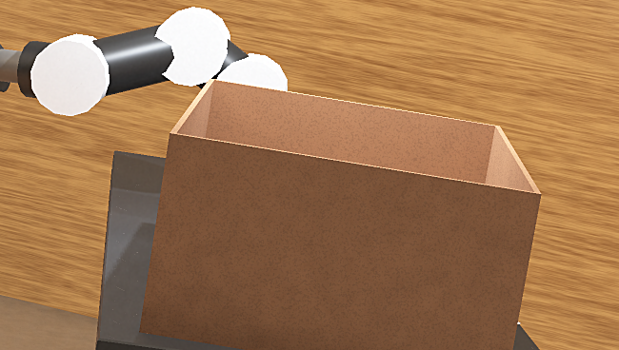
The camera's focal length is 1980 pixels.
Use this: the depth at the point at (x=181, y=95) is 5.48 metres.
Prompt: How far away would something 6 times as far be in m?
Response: 32.88 metres

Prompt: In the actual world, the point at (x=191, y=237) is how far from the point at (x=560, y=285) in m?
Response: 3.18 metres

